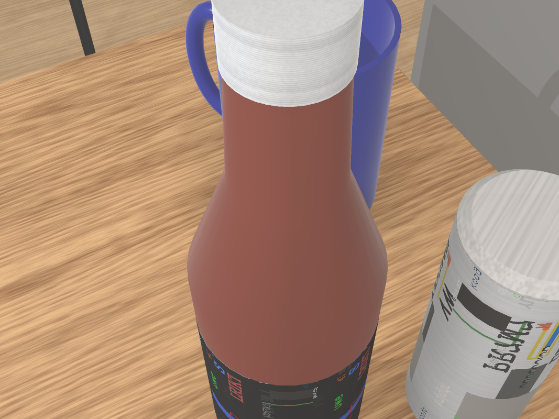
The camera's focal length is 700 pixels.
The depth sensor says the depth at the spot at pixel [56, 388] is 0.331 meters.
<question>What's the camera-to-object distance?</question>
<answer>0.331 meters.</answer>
